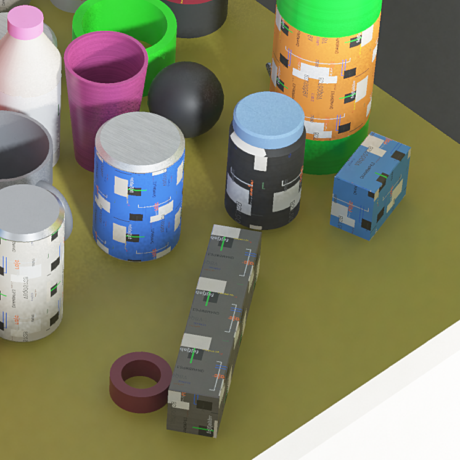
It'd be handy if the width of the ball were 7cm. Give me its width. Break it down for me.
Distance from the camera ≈ 270.2 cm
Edges: (157, 74), (218, 119)
Span in pixels = √((218 - 157)² + (119 - 74)²) = 76 px
Focal length ≈ 3130 px
Physical span = distance from the camera × span in pixels / focal length = 270.2 × 76 / 3130 = 6.6 cm
